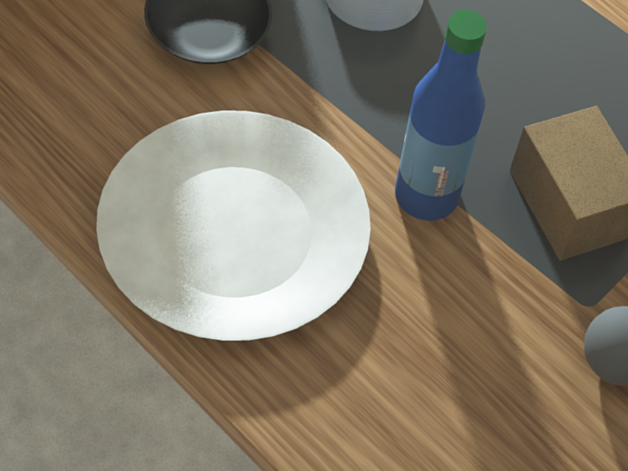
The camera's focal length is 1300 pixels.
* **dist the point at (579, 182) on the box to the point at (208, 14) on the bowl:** 40.8 centimeters.
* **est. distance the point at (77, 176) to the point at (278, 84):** 21.2 centimeters.
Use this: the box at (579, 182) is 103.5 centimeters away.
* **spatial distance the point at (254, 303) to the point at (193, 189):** 12 centimeters.
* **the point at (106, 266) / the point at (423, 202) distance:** 26.1 centimeters.
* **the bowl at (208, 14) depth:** 118.3 centimeters.
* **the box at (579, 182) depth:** 103.5 centimeters.
